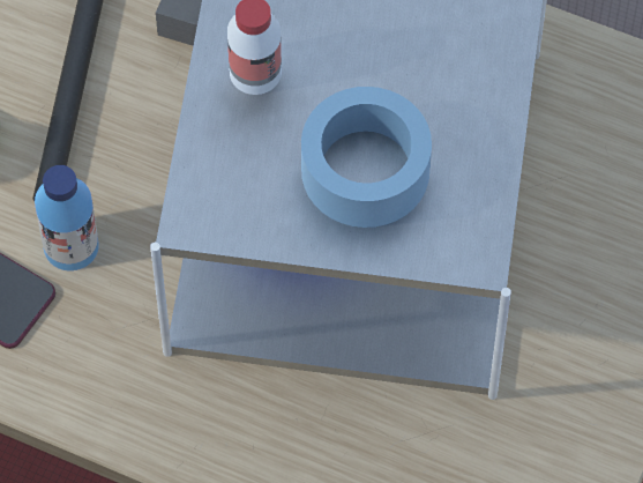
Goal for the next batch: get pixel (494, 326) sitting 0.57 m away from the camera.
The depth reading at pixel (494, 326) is 2.58 m.
